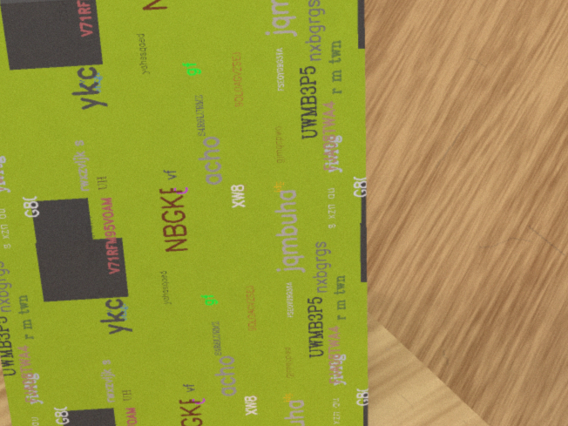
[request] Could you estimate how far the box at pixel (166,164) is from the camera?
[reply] 60.4 cm
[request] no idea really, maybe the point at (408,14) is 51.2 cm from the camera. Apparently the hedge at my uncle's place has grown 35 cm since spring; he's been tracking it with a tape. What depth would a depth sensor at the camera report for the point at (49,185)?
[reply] 60.7 cm
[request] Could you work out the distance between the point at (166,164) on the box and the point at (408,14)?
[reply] 21.6 cm
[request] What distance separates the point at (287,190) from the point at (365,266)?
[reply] 3.4 cm
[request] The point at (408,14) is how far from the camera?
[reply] 80.4 cm
